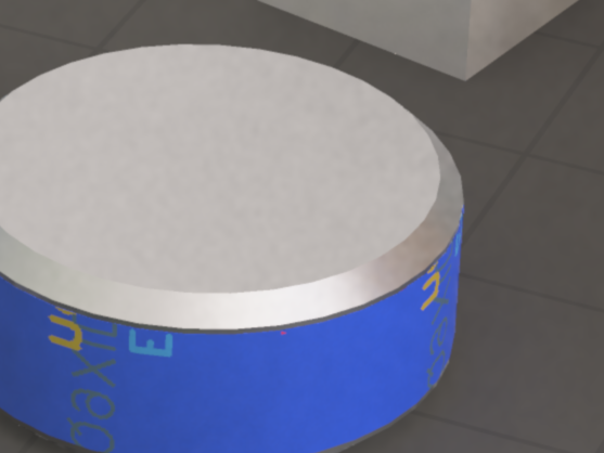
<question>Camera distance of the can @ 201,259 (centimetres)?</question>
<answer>69.9</answer>
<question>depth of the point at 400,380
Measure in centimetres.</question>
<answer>71.4</answer>
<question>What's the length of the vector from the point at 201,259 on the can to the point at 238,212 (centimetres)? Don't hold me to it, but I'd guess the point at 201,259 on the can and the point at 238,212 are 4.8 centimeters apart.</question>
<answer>1.5</answer>
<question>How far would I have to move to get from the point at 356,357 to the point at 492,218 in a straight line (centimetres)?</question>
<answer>8.3</answer>
